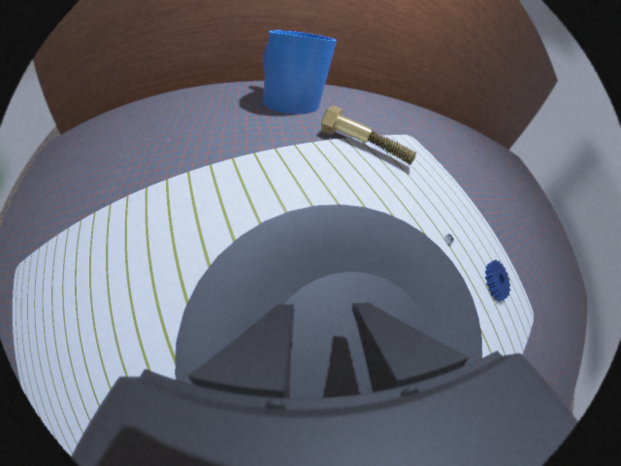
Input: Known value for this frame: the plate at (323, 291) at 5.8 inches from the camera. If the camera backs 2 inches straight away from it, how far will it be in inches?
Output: 7.8 inches.
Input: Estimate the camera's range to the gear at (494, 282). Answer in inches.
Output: Approximately 6.9 inches.
